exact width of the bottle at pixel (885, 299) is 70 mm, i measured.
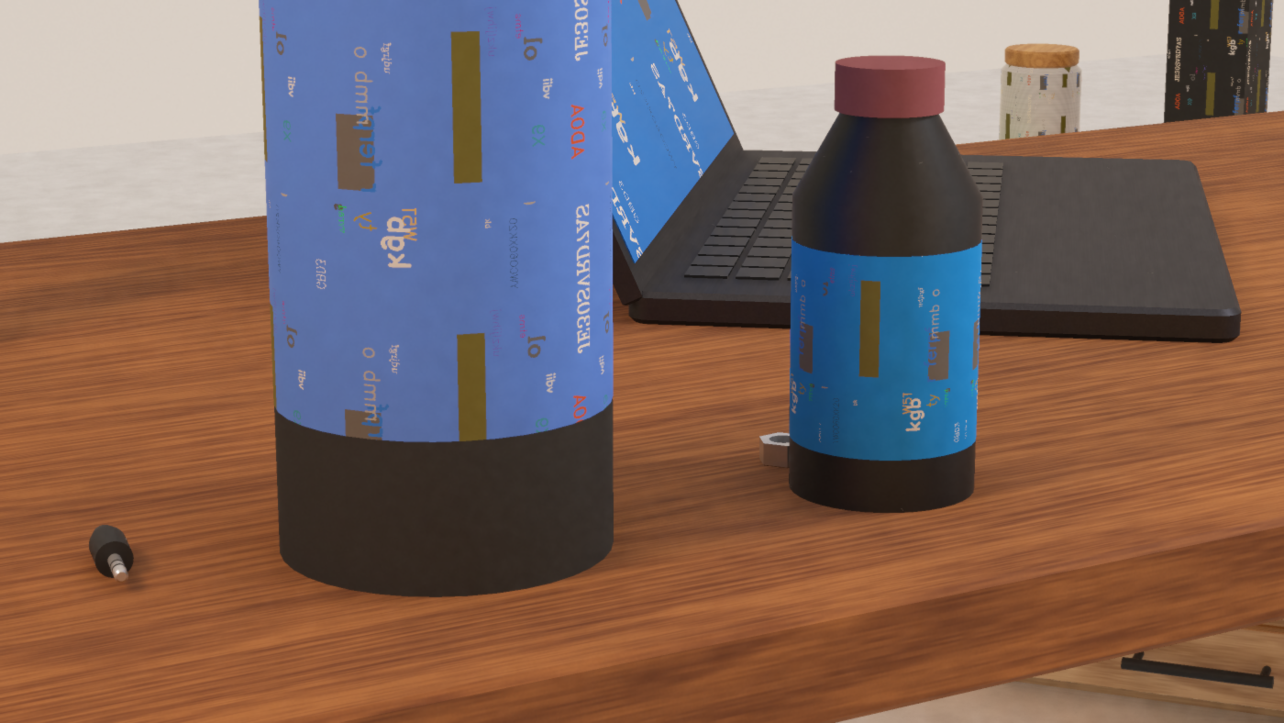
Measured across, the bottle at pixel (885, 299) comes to 70 mm.
